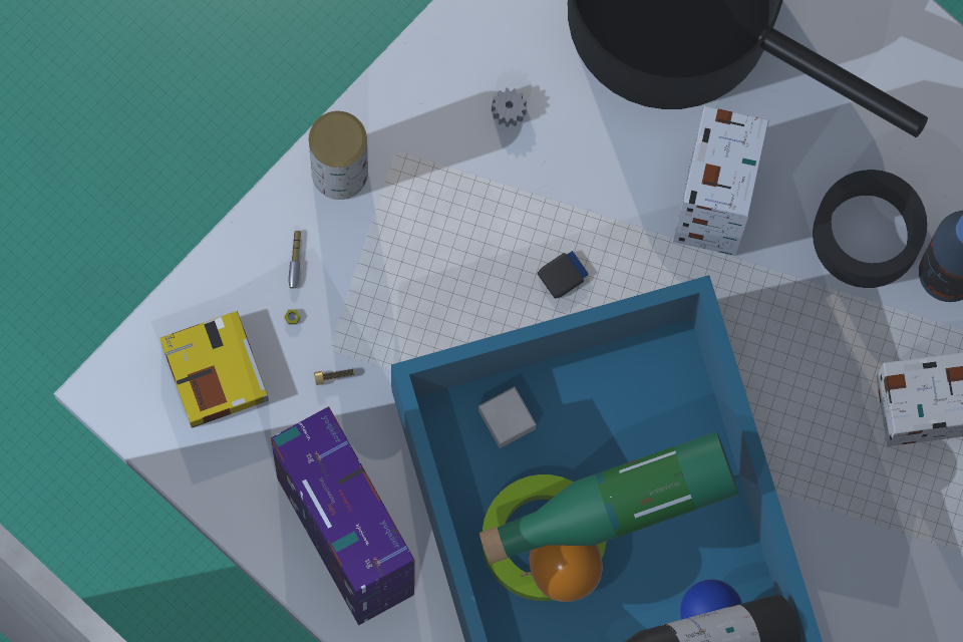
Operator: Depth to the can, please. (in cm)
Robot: 400 cm.
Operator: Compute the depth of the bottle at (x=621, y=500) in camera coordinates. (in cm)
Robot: 392 cm.
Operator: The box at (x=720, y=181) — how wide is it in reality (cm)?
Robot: 6 cm.
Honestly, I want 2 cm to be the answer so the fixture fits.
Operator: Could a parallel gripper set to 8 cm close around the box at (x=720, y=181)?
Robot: Yep.
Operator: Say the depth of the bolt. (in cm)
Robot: 409 cm.
